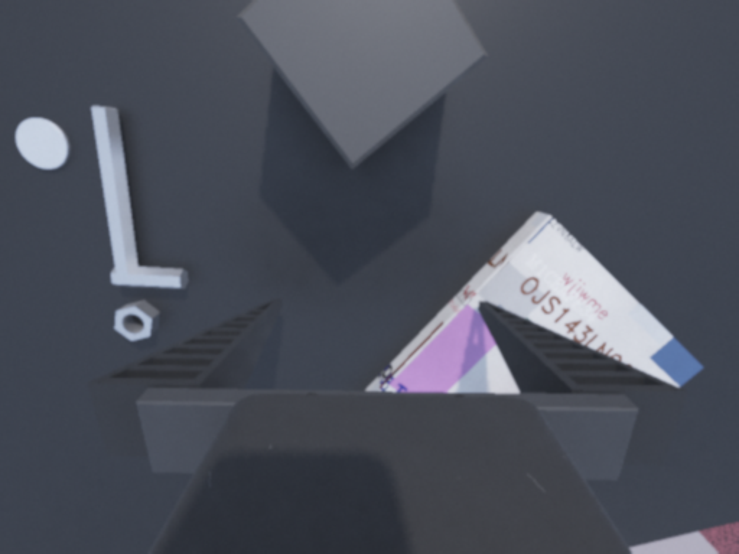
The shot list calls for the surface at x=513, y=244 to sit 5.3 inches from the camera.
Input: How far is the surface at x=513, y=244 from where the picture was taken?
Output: 6.7 inches
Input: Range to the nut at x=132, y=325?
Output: 7 inches
